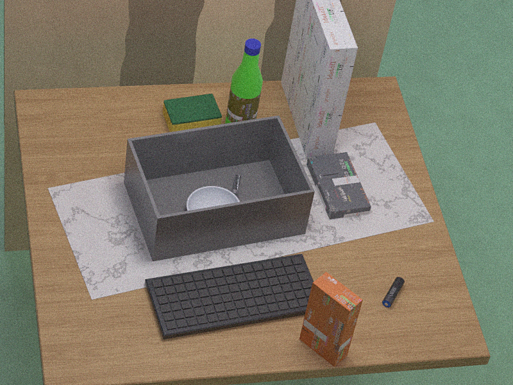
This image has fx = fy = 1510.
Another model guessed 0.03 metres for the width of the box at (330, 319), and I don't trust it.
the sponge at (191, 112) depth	2.99 metres
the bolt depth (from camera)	2.9 metres
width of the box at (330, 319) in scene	0.09 metres
